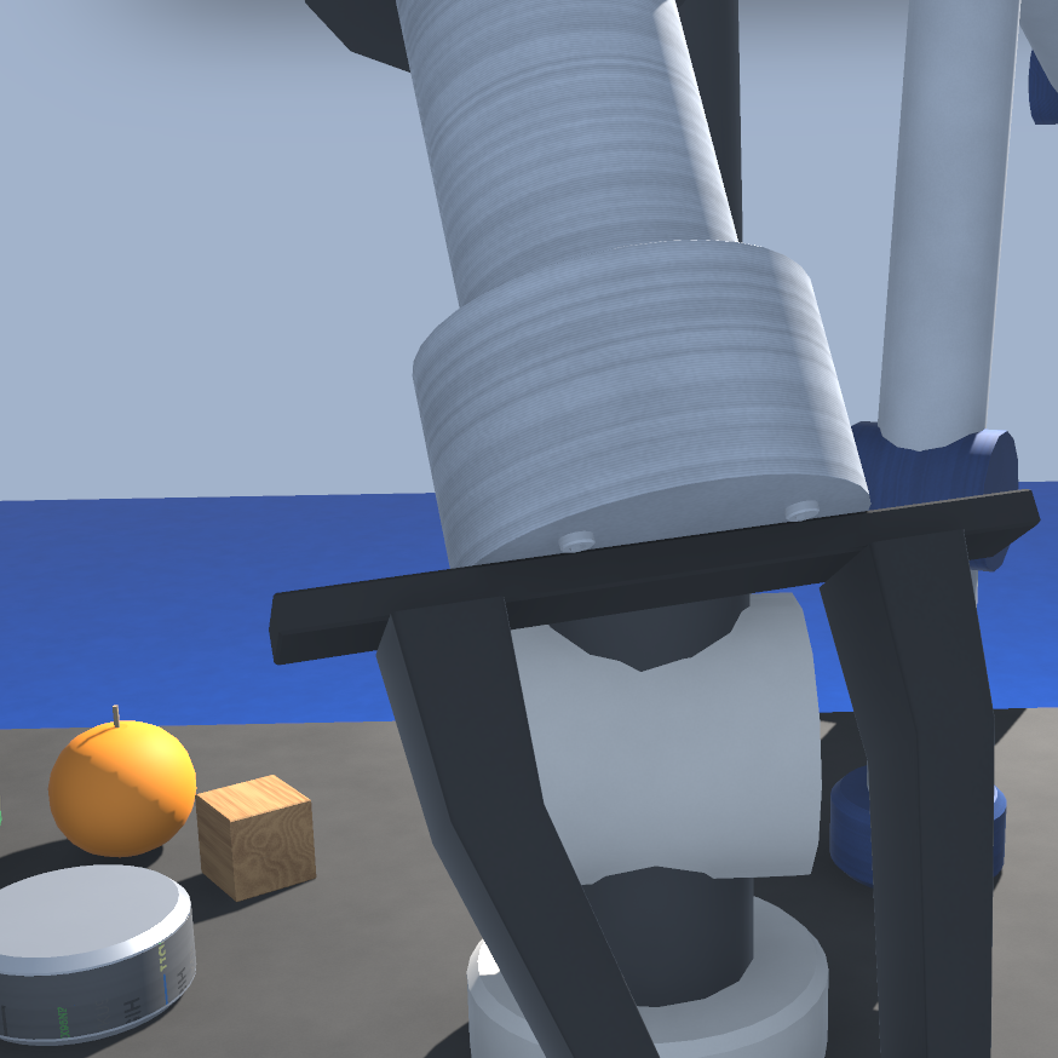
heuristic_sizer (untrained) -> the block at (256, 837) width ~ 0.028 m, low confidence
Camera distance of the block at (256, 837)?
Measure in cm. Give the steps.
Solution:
Real span ≈ 5.2 cm
Endpoints: (200, 852), (311, 823)
Apparent span = √((311 − 200)² + (852 − 823)²) = 115 px
Focal length ≈ 1640 px
Depth = focal length × real span / apparent span = 1640 × 5.2 / 115 = 74.2 cm
